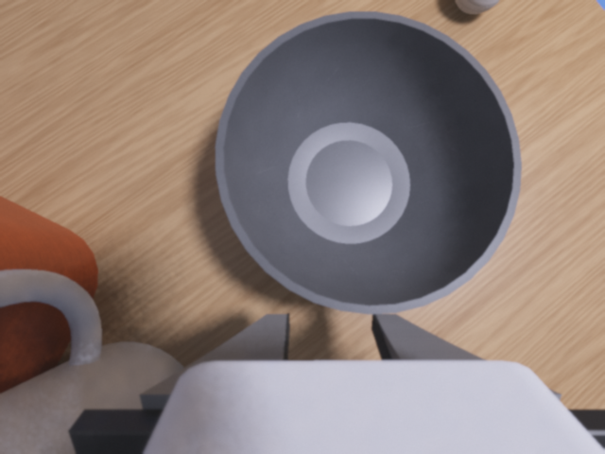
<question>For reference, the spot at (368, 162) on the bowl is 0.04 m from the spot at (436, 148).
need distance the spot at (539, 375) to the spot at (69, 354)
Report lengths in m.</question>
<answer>~0.28 m.</answer>
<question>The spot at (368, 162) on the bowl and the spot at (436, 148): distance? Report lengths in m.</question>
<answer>0.04 m.</answer>
